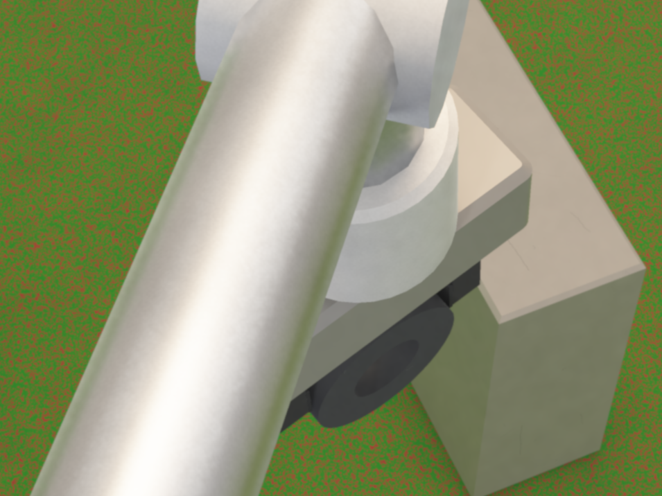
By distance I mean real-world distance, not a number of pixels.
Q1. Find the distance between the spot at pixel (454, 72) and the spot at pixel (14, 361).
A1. approx. 54 cm

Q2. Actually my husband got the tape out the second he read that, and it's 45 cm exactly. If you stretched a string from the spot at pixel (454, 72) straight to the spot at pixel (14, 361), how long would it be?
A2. 45 cm

